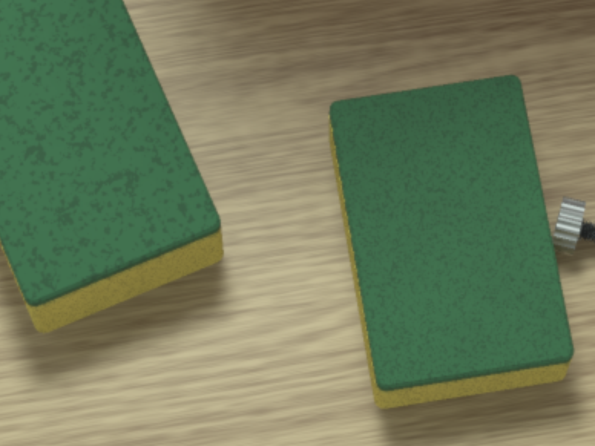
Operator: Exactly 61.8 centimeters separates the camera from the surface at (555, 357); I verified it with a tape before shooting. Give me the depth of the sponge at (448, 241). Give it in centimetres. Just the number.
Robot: 62.7
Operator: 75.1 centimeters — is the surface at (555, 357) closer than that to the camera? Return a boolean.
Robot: True
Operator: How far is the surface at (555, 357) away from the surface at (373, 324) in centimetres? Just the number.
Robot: 4.4
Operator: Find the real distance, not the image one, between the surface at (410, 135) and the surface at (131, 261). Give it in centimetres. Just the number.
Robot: 7.5
